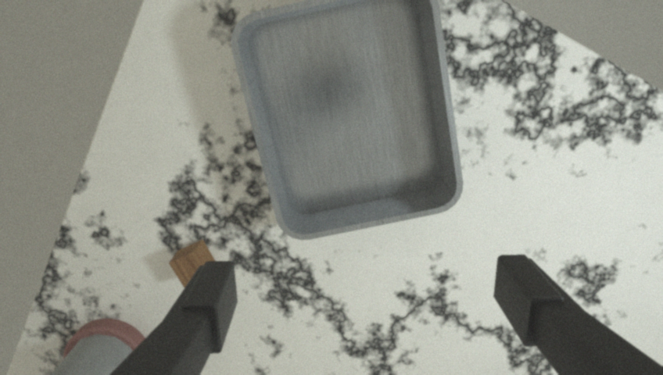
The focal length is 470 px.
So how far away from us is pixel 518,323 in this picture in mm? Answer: Approx. 125 millimetres.
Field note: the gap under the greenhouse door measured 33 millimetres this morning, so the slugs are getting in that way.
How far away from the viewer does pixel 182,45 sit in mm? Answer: Approx. 444 millimetres.
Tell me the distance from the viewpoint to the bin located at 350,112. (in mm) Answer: Approx. 461 millimetres.
